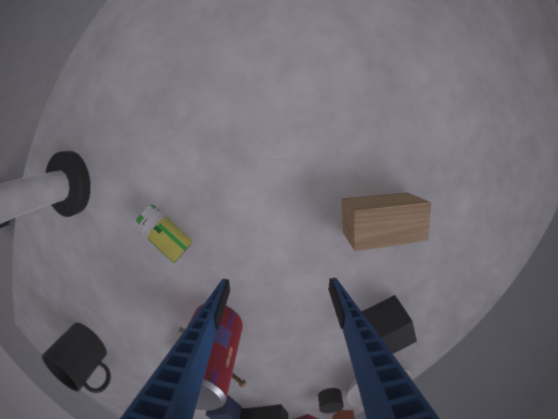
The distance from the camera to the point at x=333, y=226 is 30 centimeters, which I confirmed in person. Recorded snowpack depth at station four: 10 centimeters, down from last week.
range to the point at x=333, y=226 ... 30 centimeters
